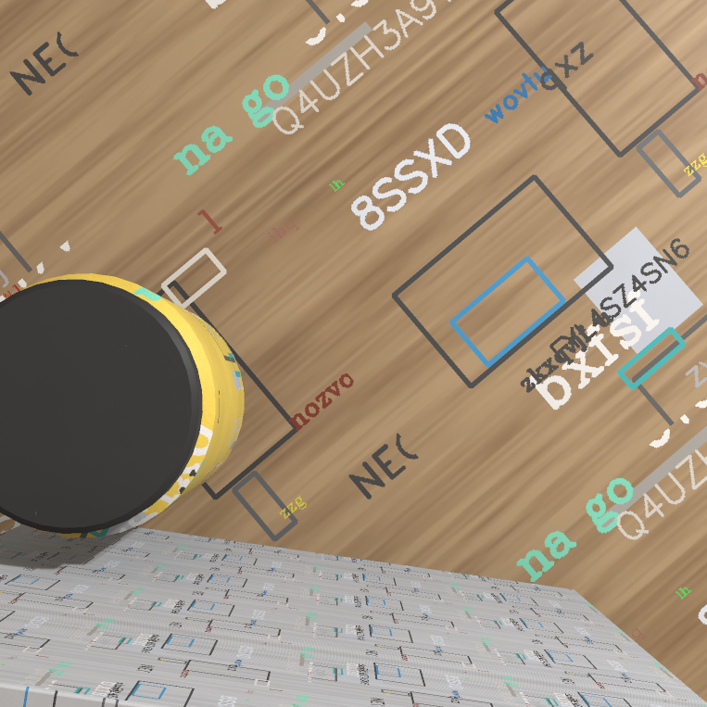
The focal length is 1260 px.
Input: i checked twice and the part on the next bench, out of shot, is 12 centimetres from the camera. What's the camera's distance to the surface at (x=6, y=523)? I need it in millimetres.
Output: 537
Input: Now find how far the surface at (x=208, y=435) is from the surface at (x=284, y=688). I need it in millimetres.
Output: 130
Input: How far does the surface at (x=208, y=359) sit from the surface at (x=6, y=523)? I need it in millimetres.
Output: 172
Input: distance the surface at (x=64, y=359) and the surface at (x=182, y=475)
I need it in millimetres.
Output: 53
